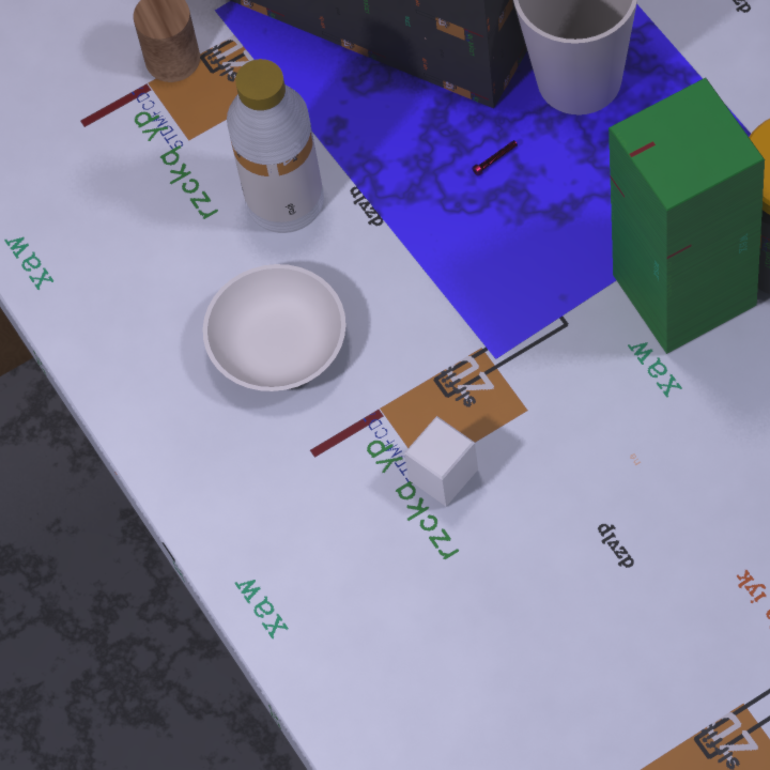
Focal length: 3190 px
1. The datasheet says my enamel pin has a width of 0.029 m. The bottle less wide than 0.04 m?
no
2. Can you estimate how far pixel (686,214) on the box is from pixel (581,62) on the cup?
0.2 m
